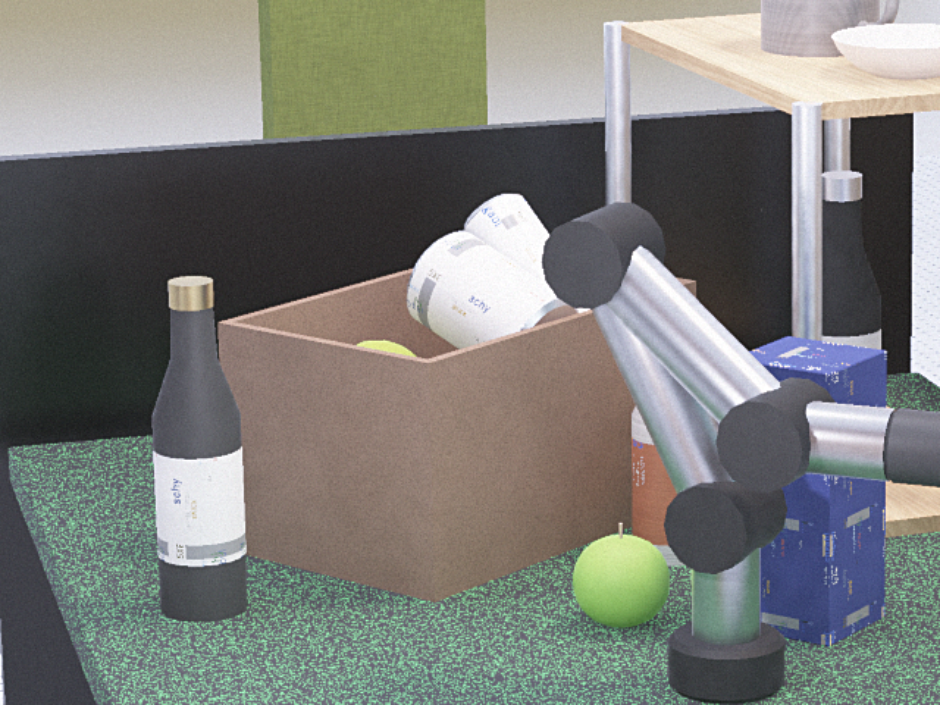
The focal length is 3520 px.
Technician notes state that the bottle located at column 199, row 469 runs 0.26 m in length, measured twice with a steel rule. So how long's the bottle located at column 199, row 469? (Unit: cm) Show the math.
Actual size = 26.0 cm (as stated)
There's nothing to calculate: the length is 26.0 cm.
